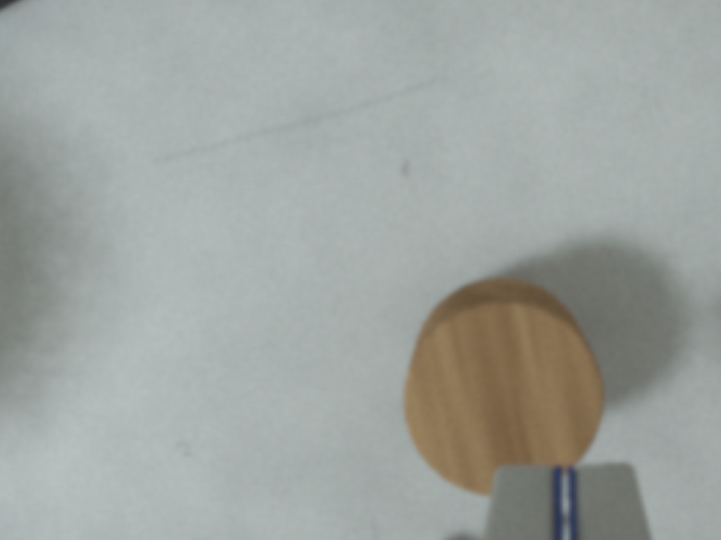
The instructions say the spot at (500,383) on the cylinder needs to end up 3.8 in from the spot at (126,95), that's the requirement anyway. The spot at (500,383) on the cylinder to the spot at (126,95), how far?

3.6 in

